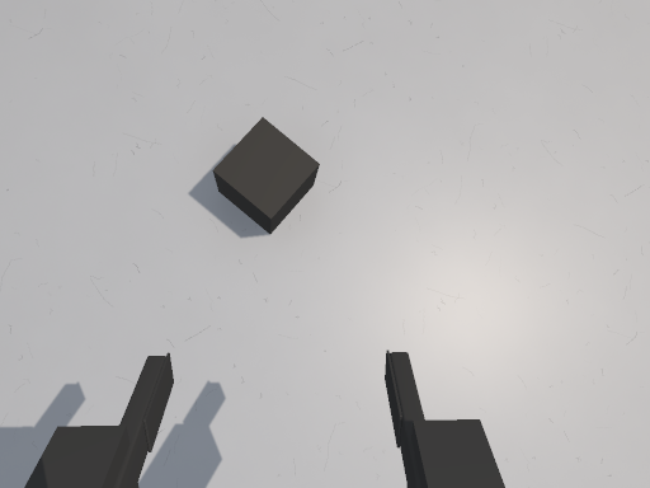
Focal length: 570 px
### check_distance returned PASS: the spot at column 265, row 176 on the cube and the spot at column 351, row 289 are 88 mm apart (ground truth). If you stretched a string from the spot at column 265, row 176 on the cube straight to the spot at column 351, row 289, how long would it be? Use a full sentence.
The direct distance between the spot at column 265, row 176 on the cube and the spot at column 351, row 289 works out to 88 mm.

